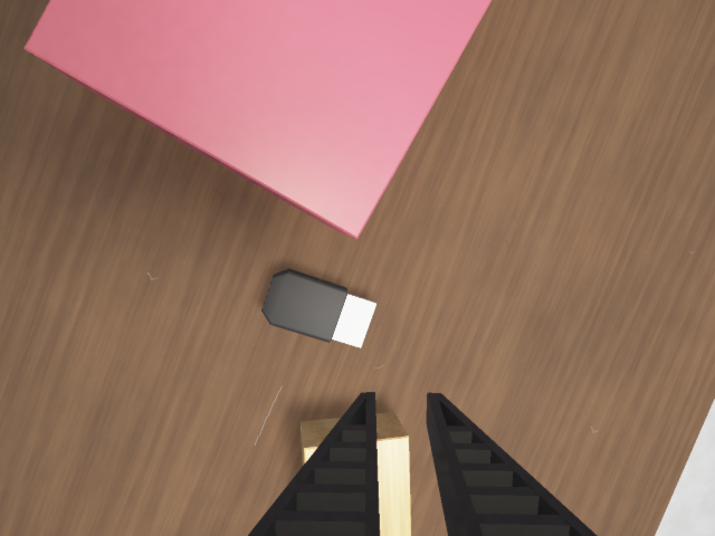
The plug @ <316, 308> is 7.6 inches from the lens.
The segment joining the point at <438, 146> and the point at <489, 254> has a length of 2 inches.
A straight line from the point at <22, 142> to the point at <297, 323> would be 4.6 inches long.
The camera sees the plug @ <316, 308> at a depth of 7.6 inches.
